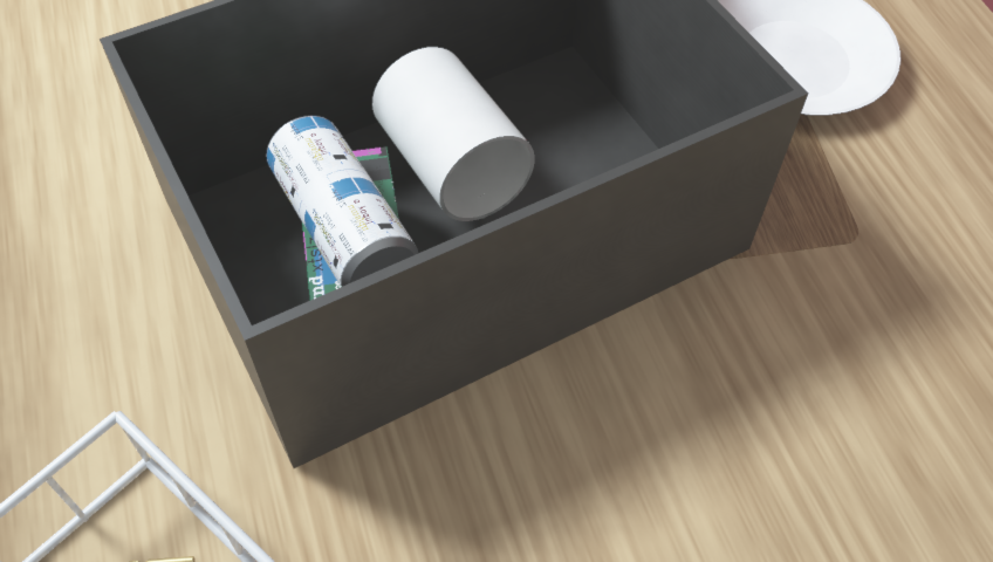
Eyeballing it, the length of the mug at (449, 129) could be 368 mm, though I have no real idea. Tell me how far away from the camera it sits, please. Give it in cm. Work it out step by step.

True size: about 13.0 cm
Opposite edges: (401, 59), (506, 204)
Size in pixels = sqrt((506 - 401)^2 + (204 - 59)^2) = 179 px
Focal length: about 1010 px
Distance = focal length * true size / size in pixels = 1010 * 13.0 / 179 = 73.4 cm
